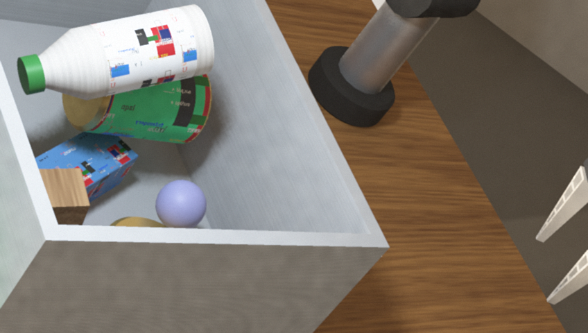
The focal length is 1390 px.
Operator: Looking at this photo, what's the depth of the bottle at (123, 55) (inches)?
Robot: 42.5
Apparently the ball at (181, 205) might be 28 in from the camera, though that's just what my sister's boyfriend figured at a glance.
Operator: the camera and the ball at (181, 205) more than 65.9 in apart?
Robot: No.
